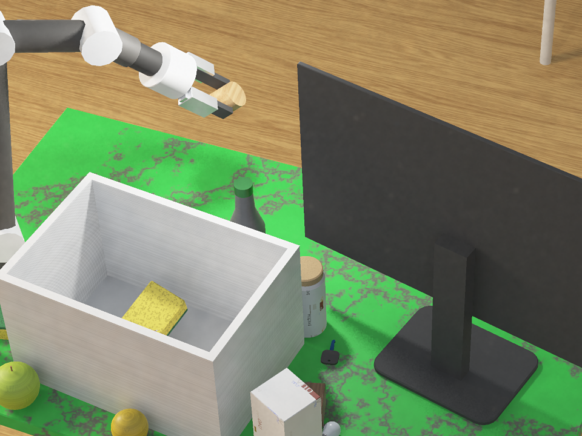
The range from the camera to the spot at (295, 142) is 3.93 metres.
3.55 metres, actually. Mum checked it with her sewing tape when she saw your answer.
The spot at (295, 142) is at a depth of 3.55 metres.
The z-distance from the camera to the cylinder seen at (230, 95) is 2.42 metres.
